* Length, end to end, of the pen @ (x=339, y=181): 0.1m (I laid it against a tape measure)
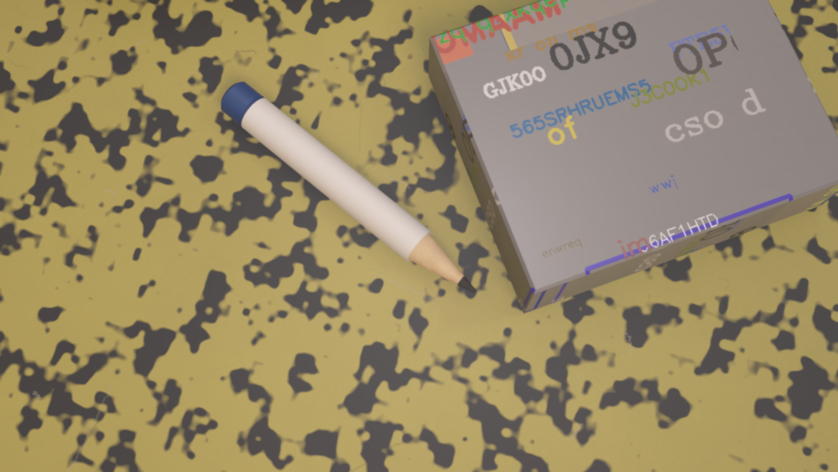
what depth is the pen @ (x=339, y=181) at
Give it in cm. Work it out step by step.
True size ≈ 10.0 cm (from the question)
Edge pixels: (226, 90), (474, 291)
Size in the image = sqrt((474 - 226)^2 + (291 - 90)^2) = 319 px
Focal length ≈ 1000 px
Distance = focal length * true size / size in the image = 1000 * 10.0 / 319 = 31.3 cm
